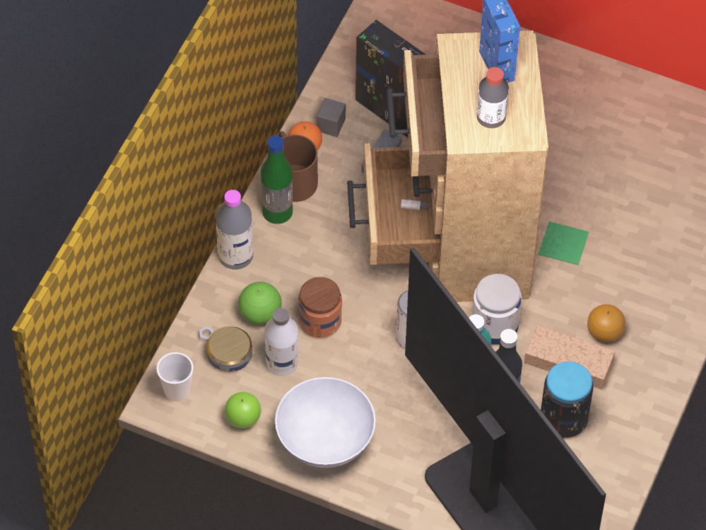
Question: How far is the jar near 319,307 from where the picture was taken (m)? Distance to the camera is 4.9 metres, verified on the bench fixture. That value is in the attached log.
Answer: 4.9 metres

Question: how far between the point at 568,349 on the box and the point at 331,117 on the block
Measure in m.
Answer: ~0.69 metres

